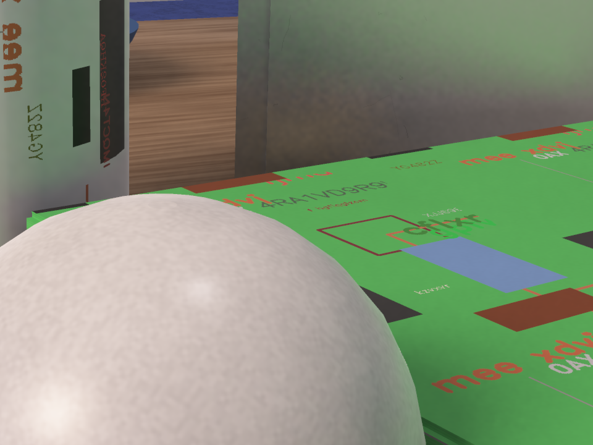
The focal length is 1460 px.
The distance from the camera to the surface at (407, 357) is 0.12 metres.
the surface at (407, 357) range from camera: 0.12 metres
